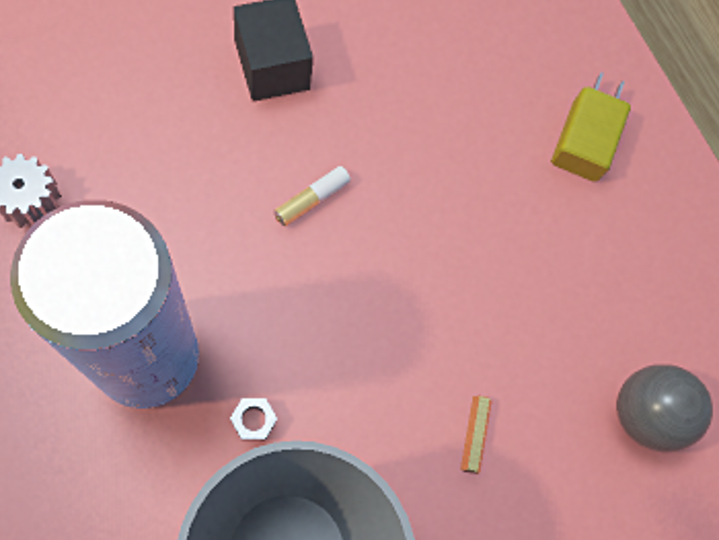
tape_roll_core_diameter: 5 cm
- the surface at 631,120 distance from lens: 45 cm
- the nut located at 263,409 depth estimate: 36 cm
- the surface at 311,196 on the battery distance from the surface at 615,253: 17 cm
